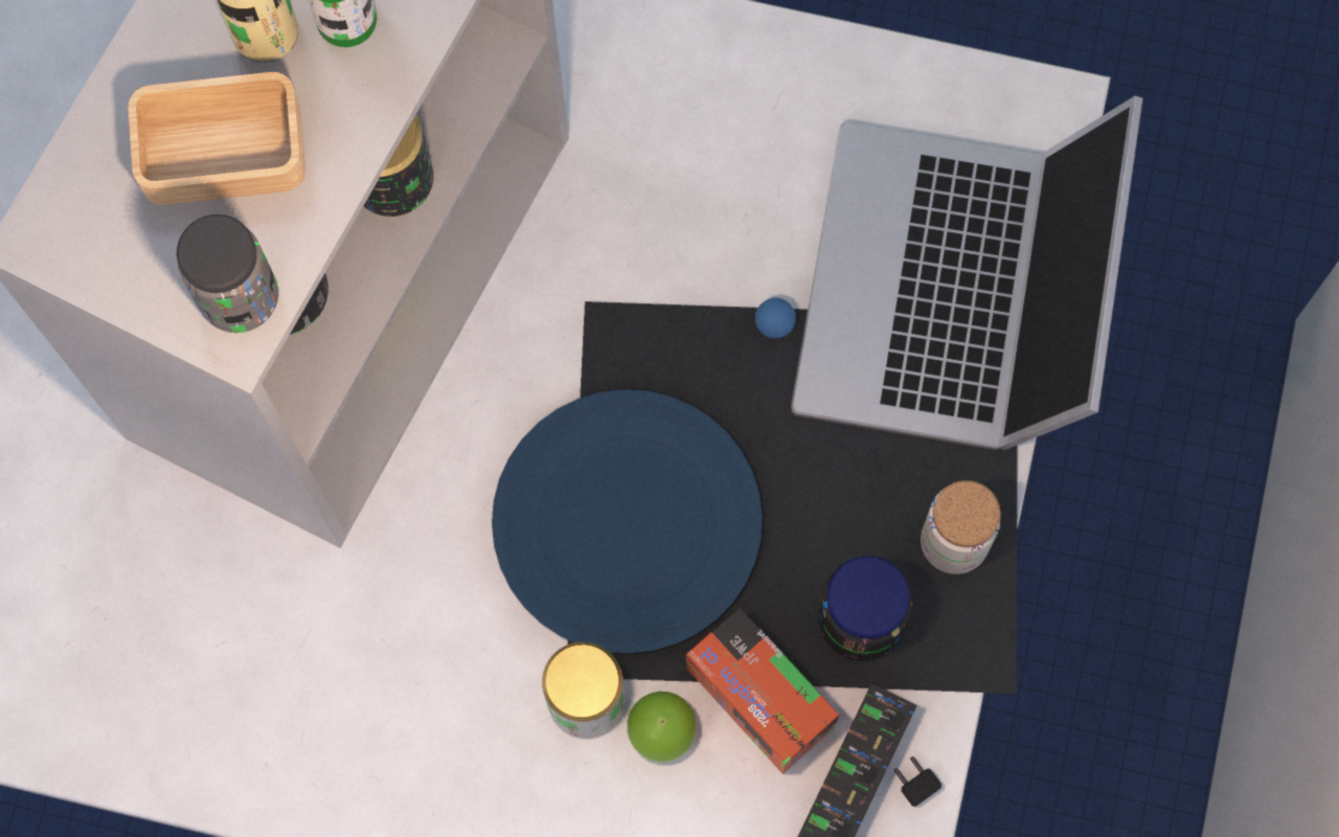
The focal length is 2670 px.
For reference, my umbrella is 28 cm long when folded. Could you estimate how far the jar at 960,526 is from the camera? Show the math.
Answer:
Physical size ≈ 6.4 cm
Opposite edges: (929, 511), (992, 542)
Apparent size = √((992 - 929)² + (542 - 511)²) = 70 px
Depth = focal length · physical size / apparent size = 2670 · 6.4 / 70 = 244.1 cm
